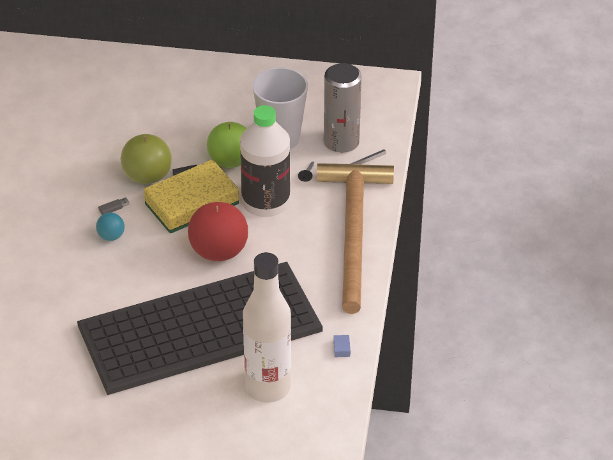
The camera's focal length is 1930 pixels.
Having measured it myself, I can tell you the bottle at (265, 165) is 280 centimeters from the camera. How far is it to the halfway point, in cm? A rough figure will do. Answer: 140
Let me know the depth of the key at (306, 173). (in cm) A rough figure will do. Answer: 294
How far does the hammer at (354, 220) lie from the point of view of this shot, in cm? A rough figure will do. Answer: 283
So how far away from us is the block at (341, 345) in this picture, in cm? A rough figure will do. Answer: 268
